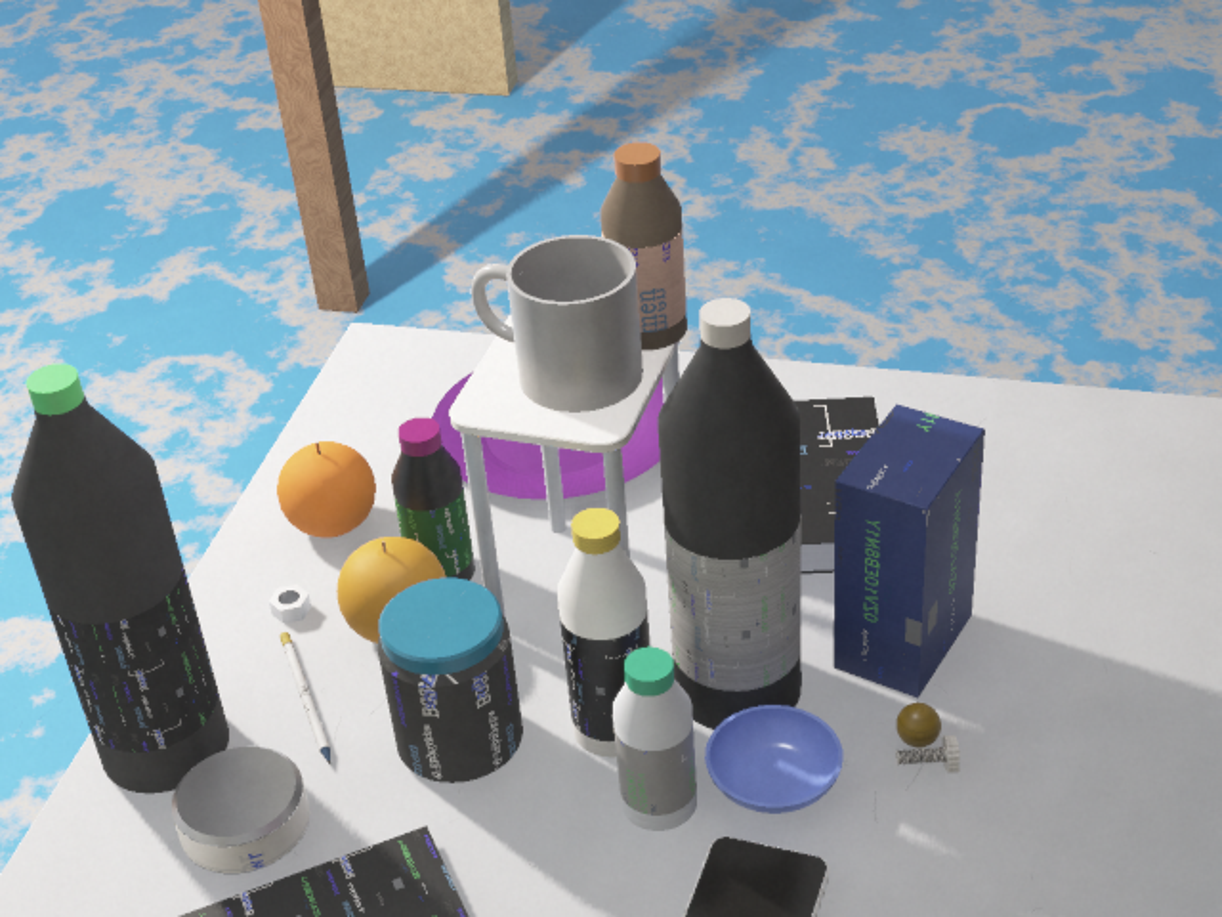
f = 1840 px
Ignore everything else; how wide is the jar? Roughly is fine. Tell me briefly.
Approximately 8 cm.
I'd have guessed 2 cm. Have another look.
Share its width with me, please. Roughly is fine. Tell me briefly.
8 cm
